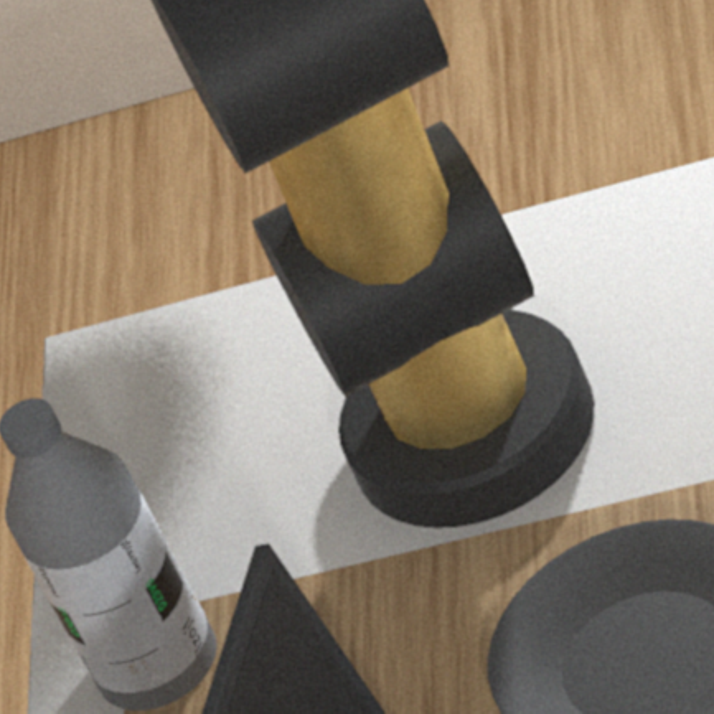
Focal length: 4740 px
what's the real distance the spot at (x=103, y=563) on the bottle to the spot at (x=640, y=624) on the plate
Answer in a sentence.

Between the spot at (x=103, y=563) on the bottle and the spot at (x=640, y=624) on the plate, the distance is 28 centimetres.

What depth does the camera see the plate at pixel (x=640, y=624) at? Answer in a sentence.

Relative to the camera, the plate at pixel (x=640, y=624) sits at a depth of 242 centimetres.

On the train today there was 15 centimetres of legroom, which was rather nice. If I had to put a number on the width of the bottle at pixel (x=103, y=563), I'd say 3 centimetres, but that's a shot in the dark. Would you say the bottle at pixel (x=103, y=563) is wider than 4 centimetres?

yep

